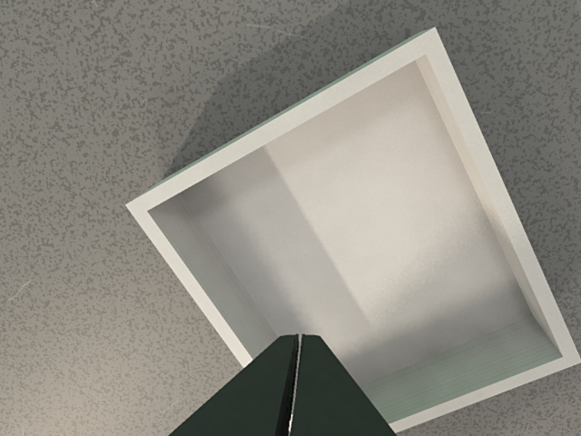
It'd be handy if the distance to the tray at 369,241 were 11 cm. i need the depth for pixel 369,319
21 cm

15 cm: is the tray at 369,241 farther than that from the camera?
yes

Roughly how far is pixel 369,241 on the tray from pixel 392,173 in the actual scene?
3 cm

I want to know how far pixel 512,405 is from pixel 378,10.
20 cm

